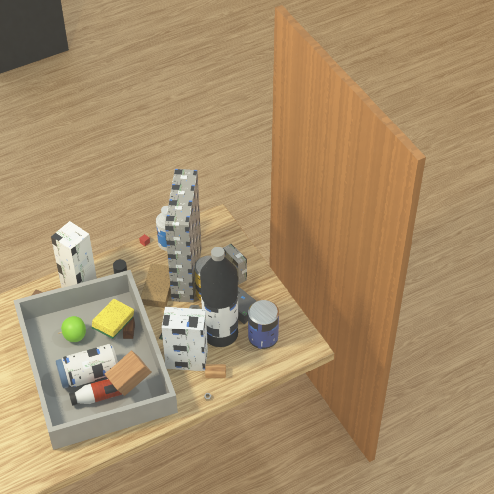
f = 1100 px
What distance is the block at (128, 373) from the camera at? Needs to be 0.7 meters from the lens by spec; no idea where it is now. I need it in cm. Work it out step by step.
Physical size ≈ 8.7 cm
Opposite edges: (113, 385), (142, 360)
Size in pixels = sqrt((142 - 113)^2 + (385 - 360)^2) = 38 px
Depth = focal length * physical size / size in pixels = 1100 * 8.7 / 38 = 251.8 cm
